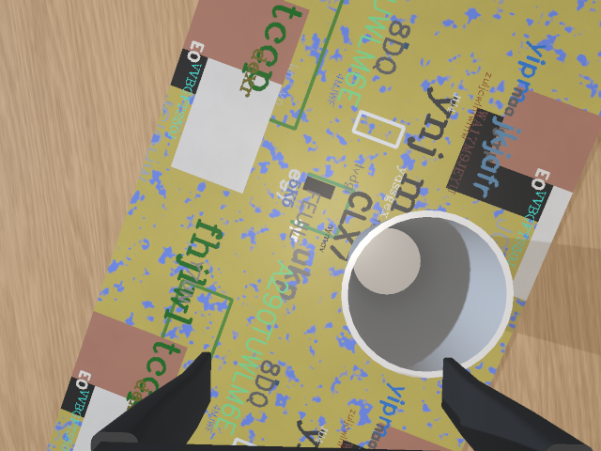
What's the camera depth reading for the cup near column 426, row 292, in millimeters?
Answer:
243 millimetres
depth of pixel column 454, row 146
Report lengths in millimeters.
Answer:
265 millimetres
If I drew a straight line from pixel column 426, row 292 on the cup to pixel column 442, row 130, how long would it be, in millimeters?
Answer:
115 millimetres
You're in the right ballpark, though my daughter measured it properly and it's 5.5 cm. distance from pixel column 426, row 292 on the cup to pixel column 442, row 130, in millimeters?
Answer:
55 millimetres
